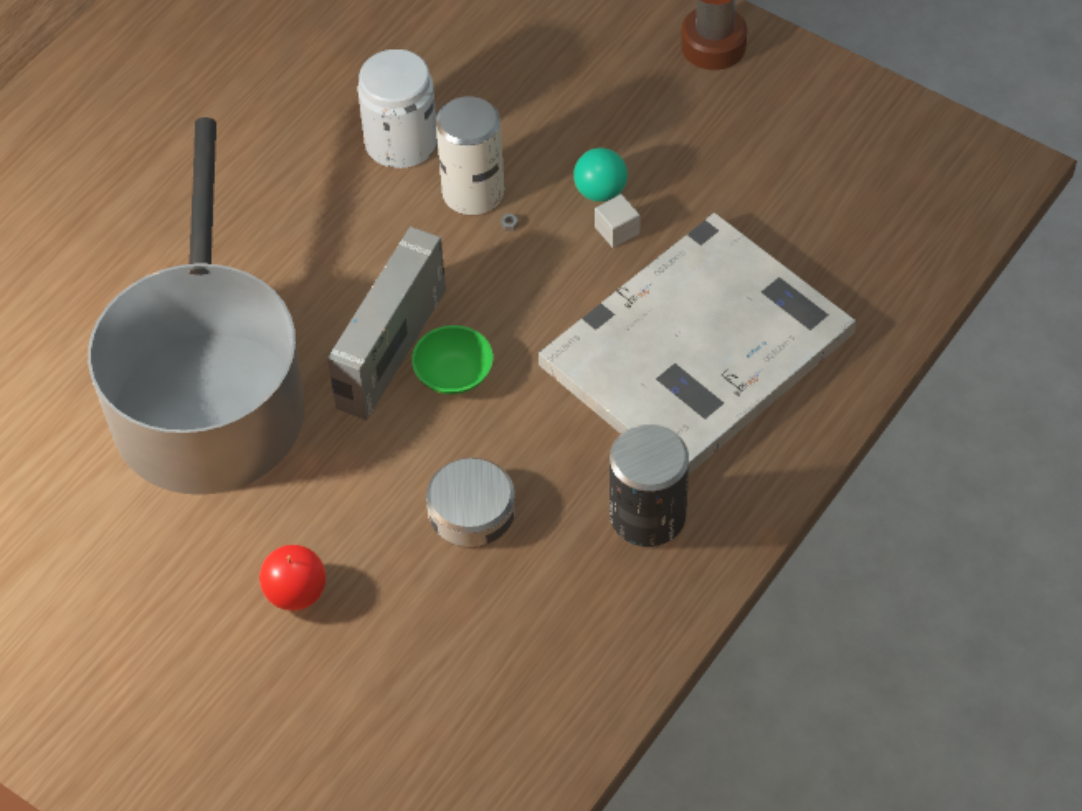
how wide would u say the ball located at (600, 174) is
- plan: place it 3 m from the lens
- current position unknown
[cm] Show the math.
Depth: about 250.2 cm
Opposite edges: (574, 175), (626, 175)
Size in pixels = 626 - 574 = 52 px
Focal length: about 2390 px
Actual size = depth * size in pixels / focal length = 250.2 * 52 / 2390 = 5.4 cm
